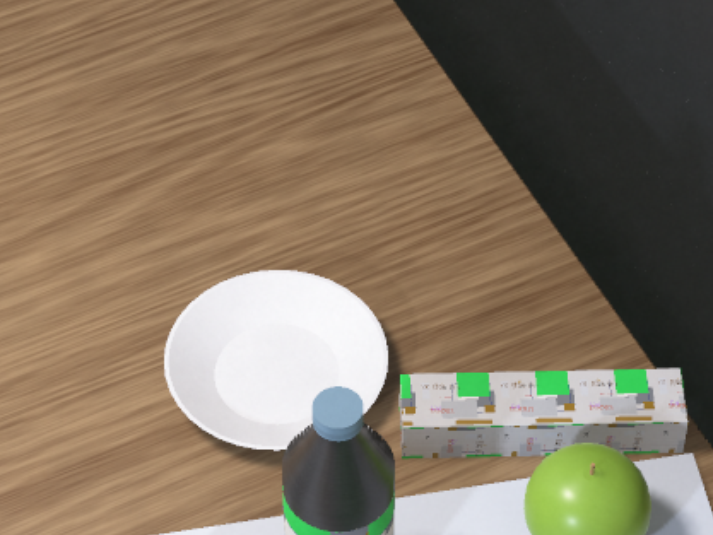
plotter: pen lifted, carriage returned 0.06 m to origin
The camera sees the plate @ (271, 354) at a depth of 1.69 m.
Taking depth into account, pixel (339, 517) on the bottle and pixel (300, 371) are 0.25 m apart.
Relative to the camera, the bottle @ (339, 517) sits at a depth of 1.45 m.
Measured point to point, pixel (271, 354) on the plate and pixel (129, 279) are 0.12 m apart.
